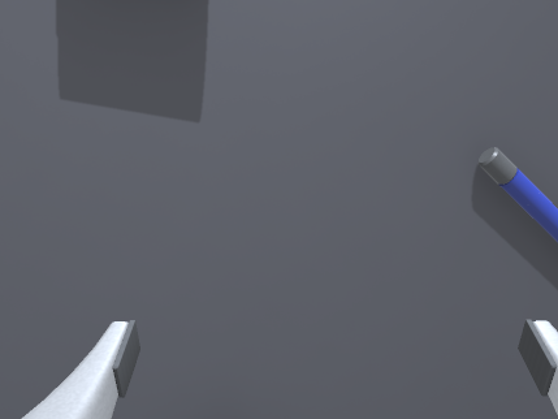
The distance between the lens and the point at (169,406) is 23.8cm.
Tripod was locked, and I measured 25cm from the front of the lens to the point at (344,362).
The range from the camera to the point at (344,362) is 25cm.
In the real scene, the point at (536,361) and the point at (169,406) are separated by 16.5cm, point to point.
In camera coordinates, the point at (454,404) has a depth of 26.3cm.
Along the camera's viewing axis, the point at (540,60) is 23.5cm out.
